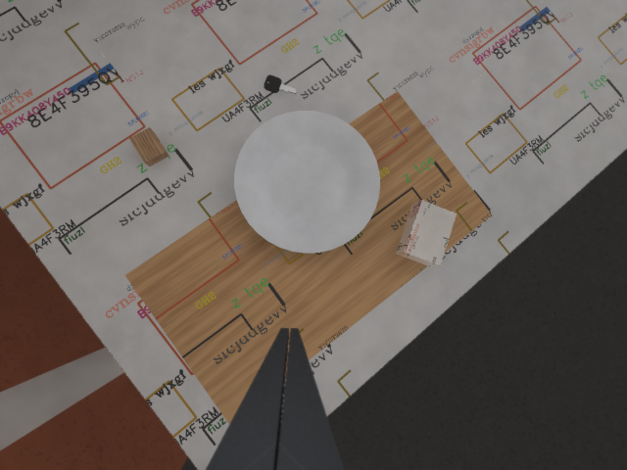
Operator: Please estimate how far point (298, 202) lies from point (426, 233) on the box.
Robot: Roughly 0.17m.
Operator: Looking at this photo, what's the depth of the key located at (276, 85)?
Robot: Around 0.428m.
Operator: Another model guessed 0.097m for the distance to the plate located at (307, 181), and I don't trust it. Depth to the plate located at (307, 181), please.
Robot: It's about 0.415m away.
